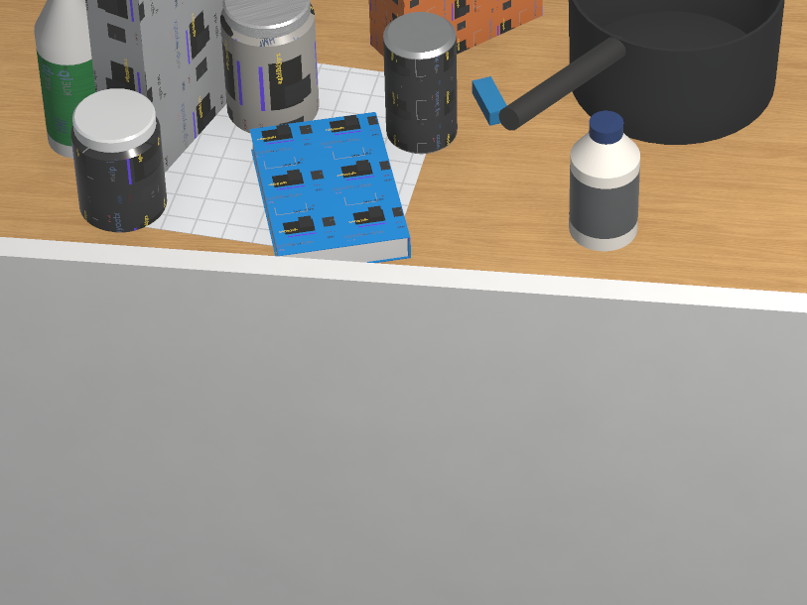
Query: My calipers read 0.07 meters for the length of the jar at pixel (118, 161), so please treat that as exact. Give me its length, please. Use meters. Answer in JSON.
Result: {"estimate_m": 0.07}
